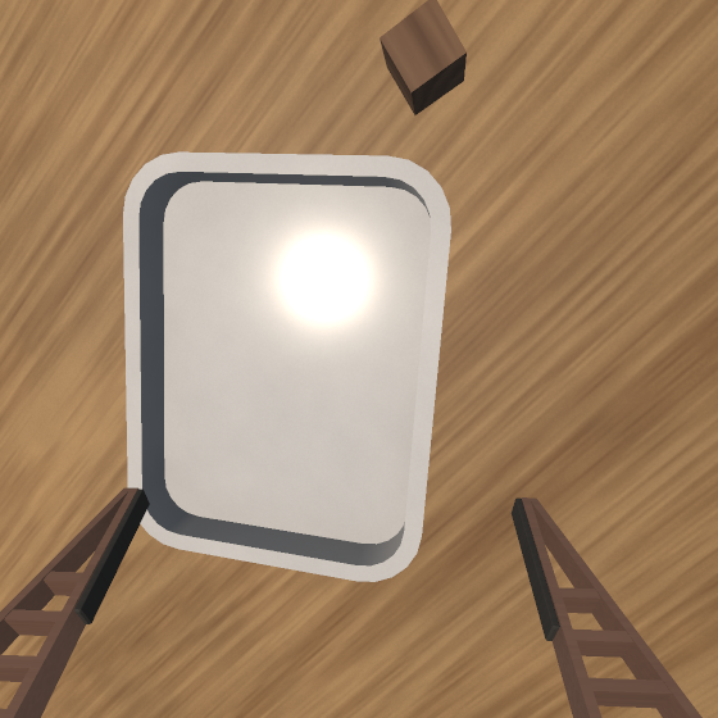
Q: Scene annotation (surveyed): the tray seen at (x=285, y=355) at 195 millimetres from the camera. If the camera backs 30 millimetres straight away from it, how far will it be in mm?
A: 225 millimetres
